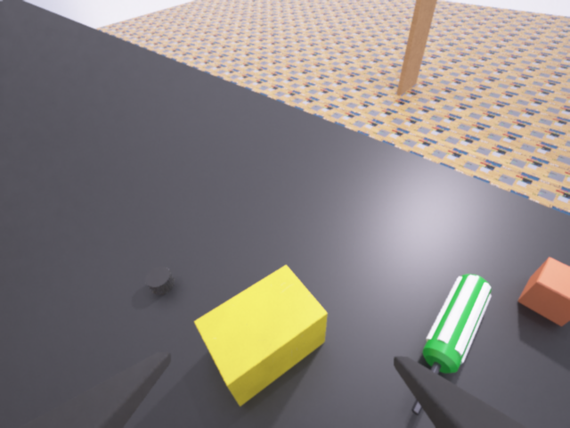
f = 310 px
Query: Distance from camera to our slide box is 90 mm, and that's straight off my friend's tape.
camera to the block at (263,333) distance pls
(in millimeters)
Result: approx. 177 mm
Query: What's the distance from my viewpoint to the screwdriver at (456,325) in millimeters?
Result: approx. 195 mm
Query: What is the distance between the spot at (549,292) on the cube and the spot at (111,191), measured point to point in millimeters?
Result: approx. 388 mm
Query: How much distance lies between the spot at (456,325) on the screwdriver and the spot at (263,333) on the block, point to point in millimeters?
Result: approx. 120 mm
